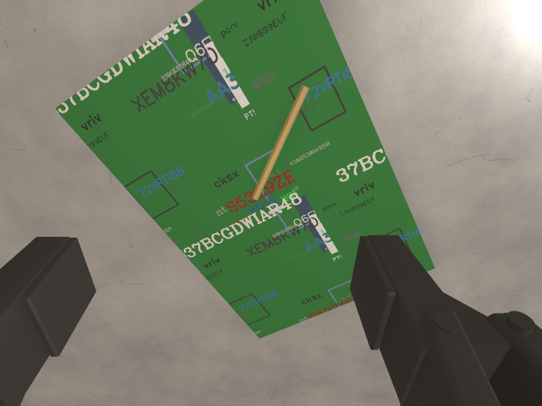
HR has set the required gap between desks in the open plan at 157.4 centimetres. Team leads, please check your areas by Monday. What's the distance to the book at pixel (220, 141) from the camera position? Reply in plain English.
The camera is 18.9 centimetres from the book at pixel (220, 141).
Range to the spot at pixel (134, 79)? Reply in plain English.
Estimated at 17.2 centimetres.
